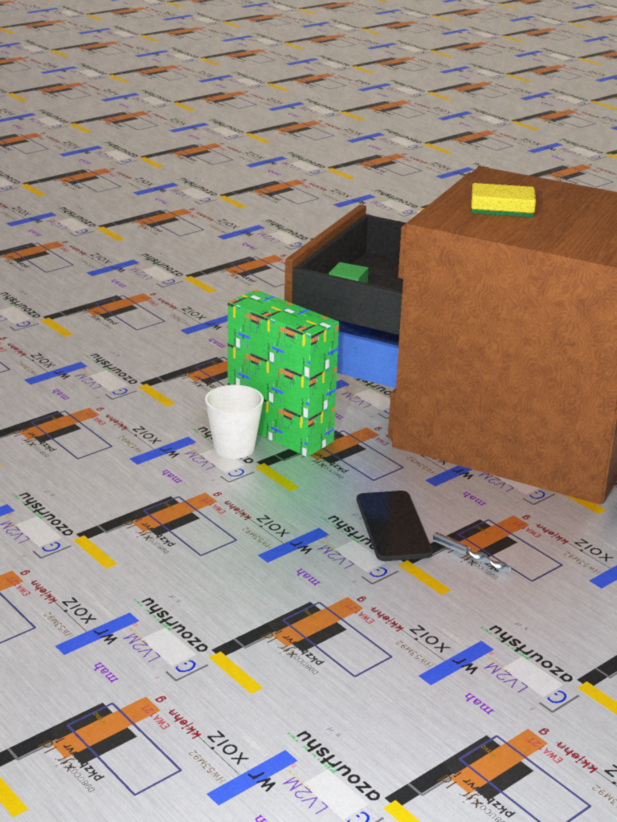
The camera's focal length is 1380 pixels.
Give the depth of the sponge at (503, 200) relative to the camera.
1.91 meters
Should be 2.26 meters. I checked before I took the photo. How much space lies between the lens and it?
2.26 meters
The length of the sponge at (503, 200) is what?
0.1 meters
